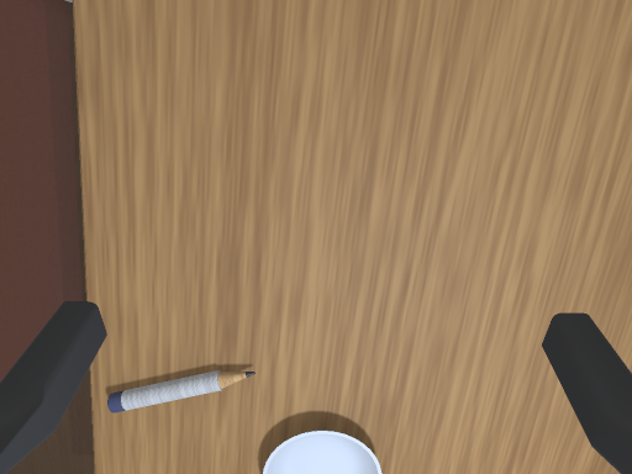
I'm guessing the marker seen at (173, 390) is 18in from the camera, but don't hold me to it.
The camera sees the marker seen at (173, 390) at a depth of 14.8in.
